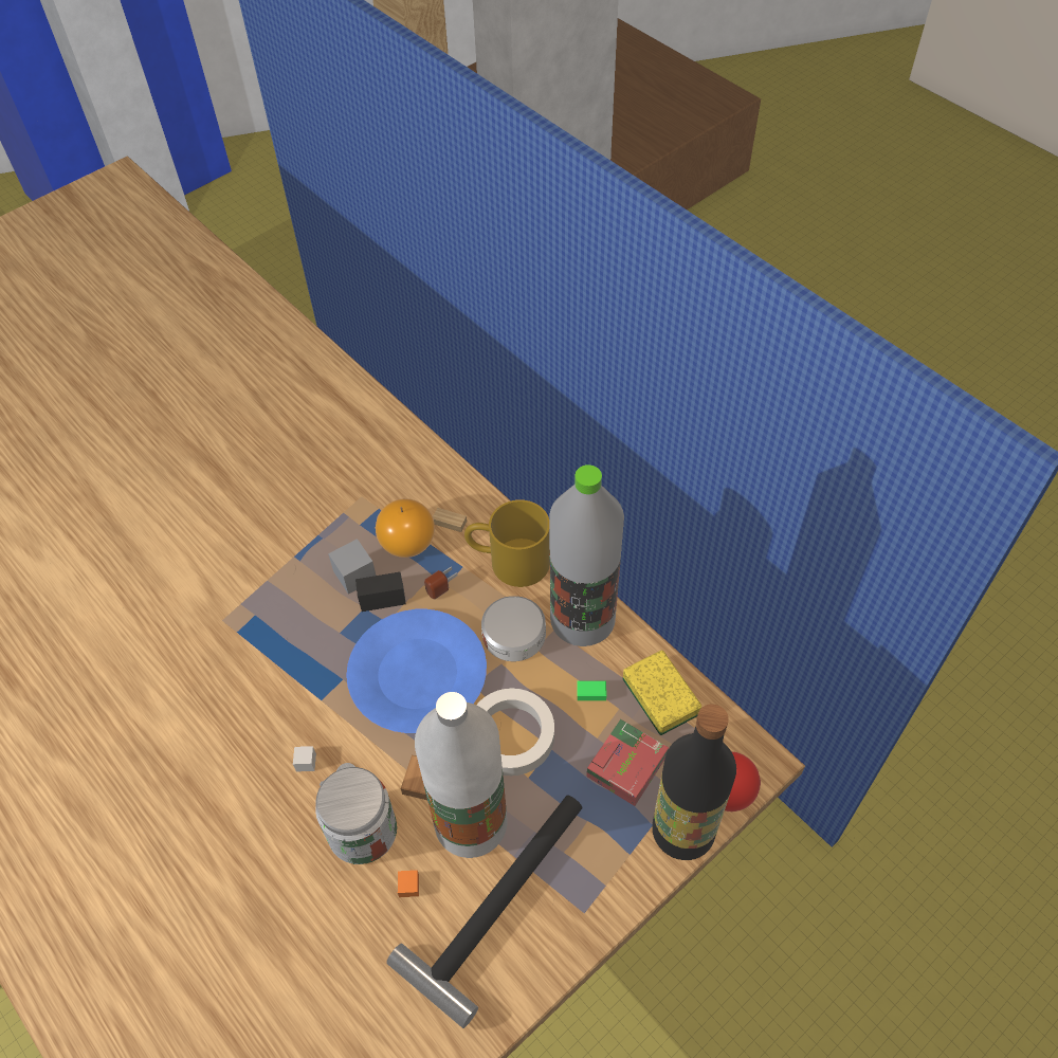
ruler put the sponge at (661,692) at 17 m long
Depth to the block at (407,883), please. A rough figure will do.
1.3 m
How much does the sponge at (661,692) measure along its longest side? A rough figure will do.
About 0.1 m, going by the photo. Is 17 m a typo?
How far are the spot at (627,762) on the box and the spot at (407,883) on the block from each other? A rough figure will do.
0.3 m
